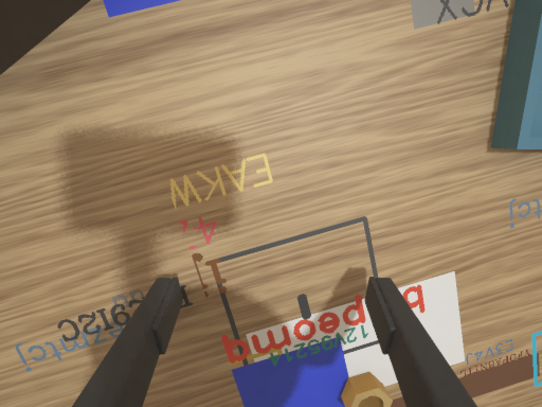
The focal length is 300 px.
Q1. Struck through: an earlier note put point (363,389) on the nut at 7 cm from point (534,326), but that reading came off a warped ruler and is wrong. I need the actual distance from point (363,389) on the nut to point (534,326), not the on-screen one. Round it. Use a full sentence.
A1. The Euclidean distance from point (363,389) on the nut to point (534,326) measures 10 cm.

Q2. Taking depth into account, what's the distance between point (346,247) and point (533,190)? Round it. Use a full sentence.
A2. From point (346,247) to point (533,190) it is 9 cm.

